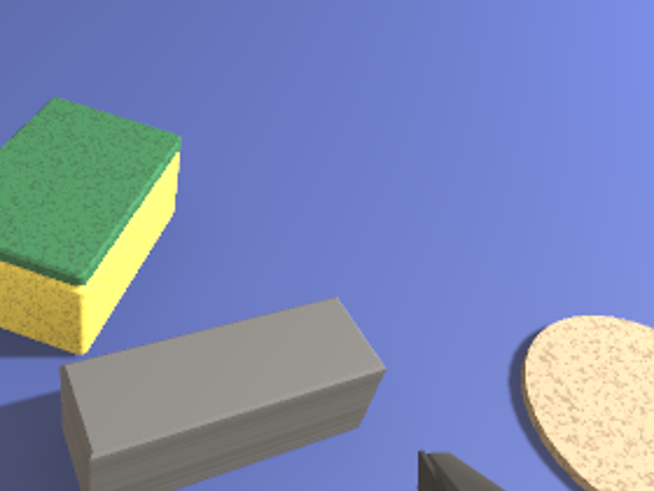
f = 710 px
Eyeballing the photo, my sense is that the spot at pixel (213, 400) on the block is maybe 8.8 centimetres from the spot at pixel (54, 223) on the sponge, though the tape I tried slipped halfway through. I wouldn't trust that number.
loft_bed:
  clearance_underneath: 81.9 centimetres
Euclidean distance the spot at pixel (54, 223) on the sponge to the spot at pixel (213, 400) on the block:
8.1 centimetres
